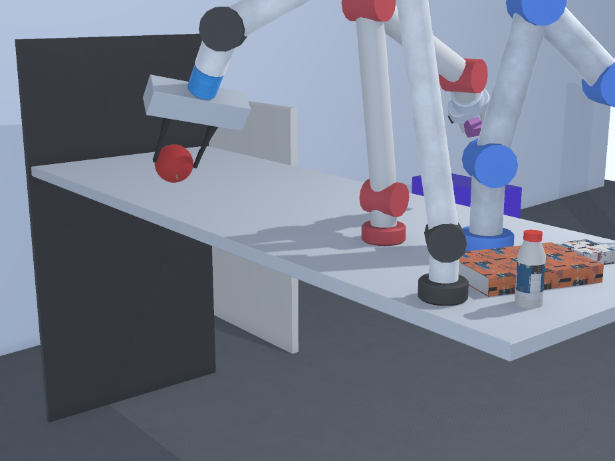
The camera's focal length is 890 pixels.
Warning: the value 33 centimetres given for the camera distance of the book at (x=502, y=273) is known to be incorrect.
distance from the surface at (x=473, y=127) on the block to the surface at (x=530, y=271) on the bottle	69 centimetres
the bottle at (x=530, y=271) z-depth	145 centimetres
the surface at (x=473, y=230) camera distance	179 centimetres
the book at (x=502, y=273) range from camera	154 centimetres
